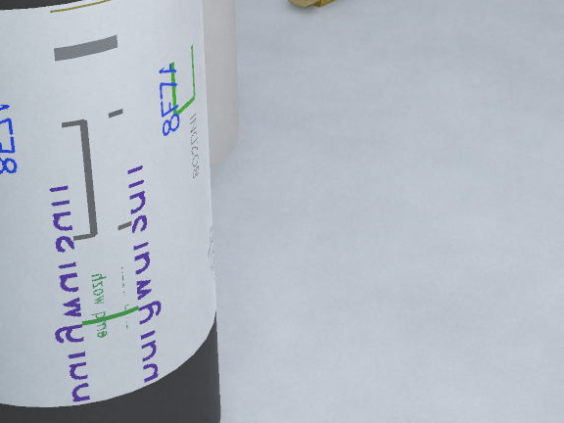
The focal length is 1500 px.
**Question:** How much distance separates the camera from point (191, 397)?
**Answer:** 42.4 centimetres

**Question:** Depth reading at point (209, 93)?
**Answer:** 57 centimetres

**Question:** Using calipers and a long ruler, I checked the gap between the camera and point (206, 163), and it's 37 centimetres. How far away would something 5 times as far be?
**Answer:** 185 centimetres

